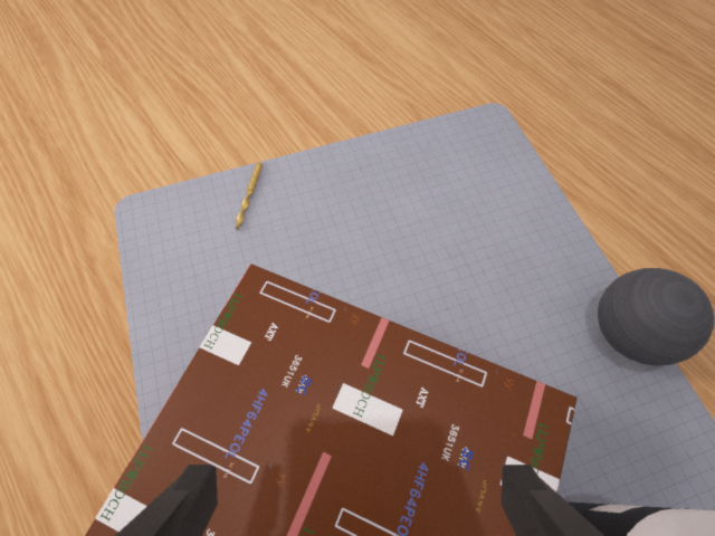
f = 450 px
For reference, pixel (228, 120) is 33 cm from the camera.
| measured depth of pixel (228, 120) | 33 cm |
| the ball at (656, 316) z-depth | 21 cm |
